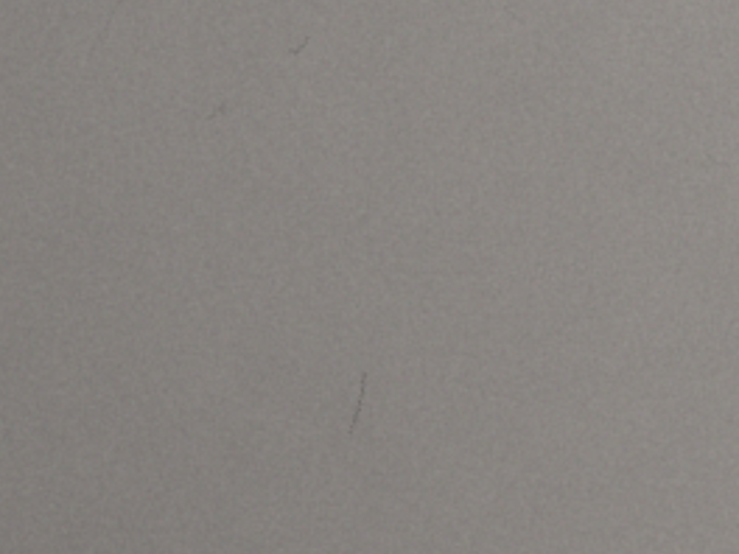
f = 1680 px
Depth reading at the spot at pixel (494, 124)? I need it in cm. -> 27.2 cm
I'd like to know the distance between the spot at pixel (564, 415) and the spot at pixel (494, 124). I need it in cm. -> 5.5 cm
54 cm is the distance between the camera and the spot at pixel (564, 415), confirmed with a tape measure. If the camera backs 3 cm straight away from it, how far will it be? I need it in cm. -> 57 cm
